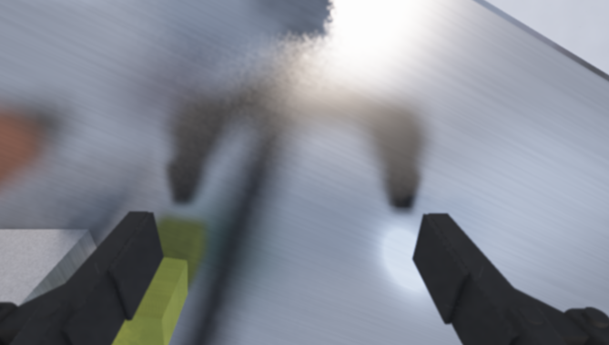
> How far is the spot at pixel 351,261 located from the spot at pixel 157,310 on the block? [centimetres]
The distance is about 8.8 centimeters.
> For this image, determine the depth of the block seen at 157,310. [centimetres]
The depth is 12.2 centimeters.
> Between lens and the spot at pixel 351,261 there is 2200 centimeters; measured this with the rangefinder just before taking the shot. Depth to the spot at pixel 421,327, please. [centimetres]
Somewhere near 17.3 centimeters.
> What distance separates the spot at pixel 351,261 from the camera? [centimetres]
That 2200 centimeters doesn't fit this picture. I'd estimate 14.9 centimeters.
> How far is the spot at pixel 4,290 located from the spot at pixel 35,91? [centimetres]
Roughly 7.5 centimeters in a straight line.
